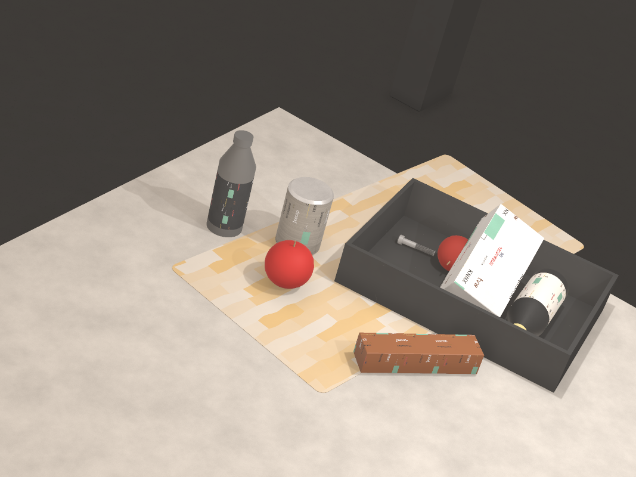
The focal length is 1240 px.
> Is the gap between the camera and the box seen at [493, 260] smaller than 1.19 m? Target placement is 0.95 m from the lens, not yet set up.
No.
